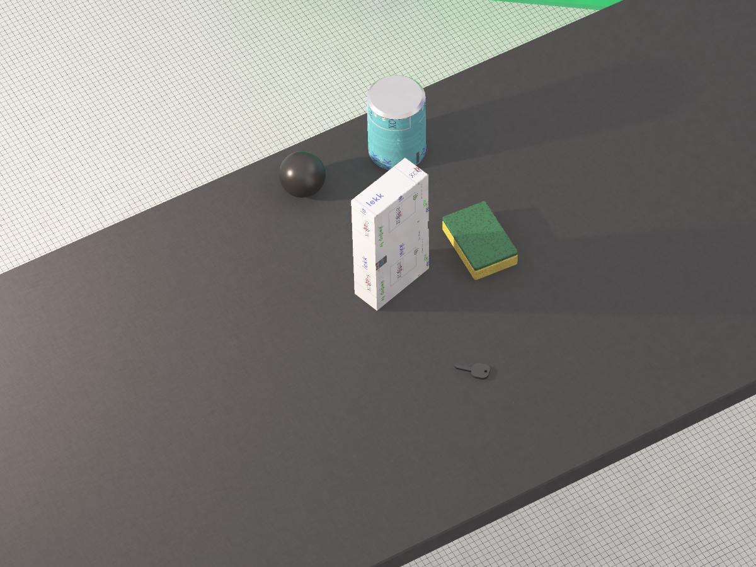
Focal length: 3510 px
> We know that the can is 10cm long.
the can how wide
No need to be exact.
approx. 6cm
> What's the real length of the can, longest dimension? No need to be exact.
10cm
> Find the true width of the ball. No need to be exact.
approx. 5cm
